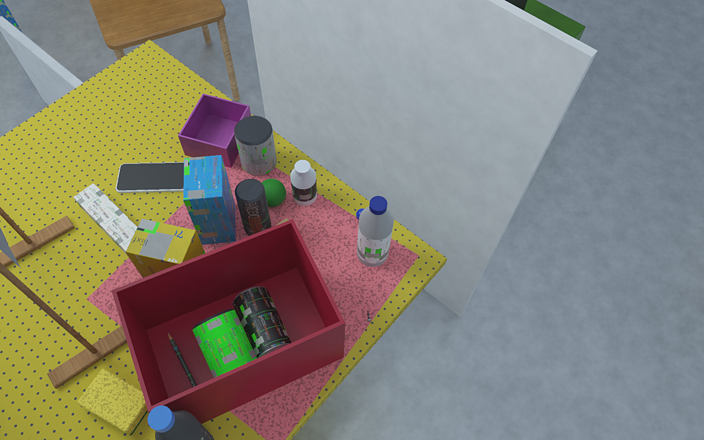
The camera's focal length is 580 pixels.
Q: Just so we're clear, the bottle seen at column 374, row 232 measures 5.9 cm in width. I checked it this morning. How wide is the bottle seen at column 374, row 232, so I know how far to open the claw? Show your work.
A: Physical size = 5.9 cm (from the question)
There's nothing to calculate: the width is 5.9 cm.
